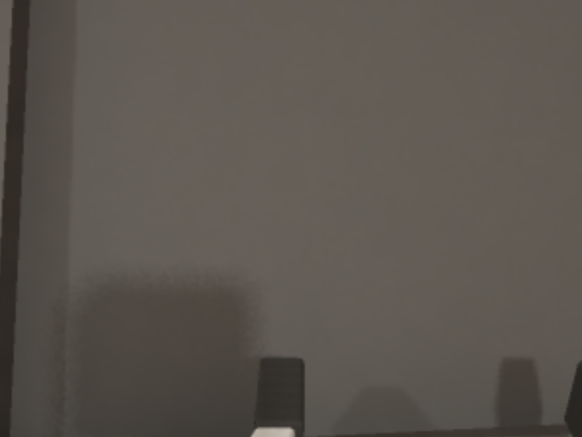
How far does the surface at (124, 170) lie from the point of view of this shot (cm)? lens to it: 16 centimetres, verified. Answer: 16 centimetres
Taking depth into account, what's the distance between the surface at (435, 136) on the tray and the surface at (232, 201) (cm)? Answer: roughly 5.7 centimetres
